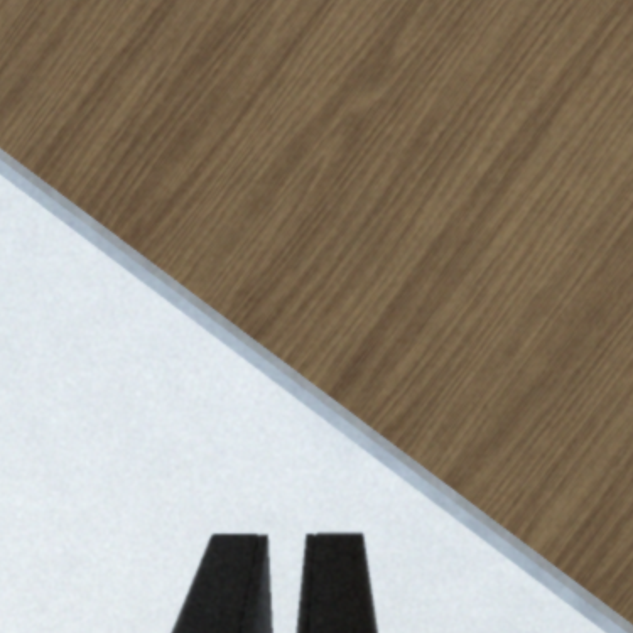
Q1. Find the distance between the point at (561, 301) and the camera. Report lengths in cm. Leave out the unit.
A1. 102.8

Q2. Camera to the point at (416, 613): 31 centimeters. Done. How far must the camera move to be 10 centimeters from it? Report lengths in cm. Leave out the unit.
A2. 21

